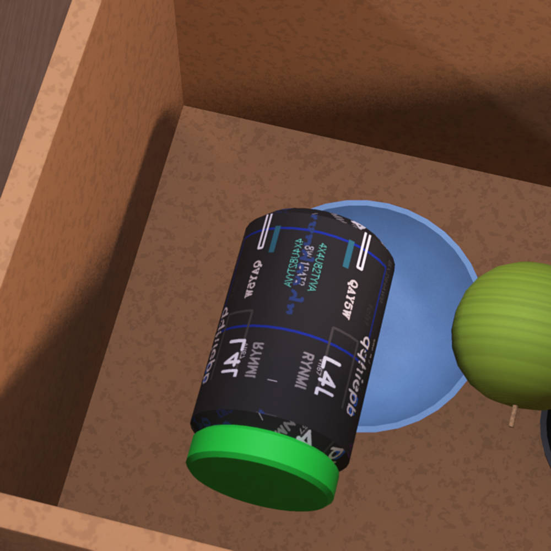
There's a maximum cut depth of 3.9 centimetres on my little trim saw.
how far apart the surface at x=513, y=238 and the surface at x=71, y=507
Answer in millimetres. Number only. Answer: 267
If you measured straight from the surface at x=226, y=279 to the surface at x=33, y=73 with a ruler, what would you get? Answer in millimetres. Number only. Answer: 875
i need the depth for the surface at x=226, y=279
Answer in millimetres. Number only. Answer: 765
